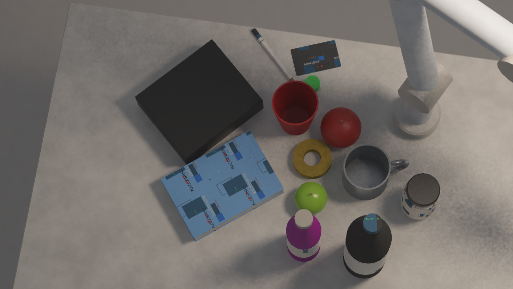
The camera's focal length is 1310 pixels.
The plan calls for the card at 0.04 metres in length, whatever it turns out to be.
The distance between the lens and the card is 2.46 metres.
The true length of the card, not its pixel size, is 0.08 metres.
